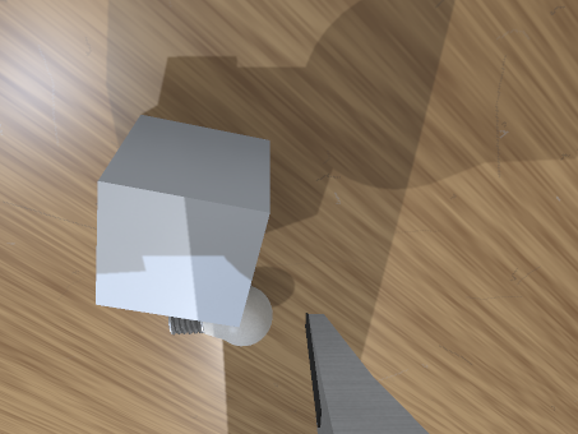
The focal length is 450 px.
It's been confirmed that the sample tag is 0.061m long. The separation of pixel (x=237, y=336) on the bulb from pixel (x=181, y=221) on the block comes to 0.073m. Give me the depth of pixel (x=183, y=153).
0.132m
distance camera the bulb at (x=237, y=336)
0.175m
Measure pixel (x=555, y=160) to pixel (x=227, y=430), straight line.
0.211m
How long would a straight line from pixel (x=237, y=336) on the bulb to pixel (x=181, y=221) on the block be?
0.073m
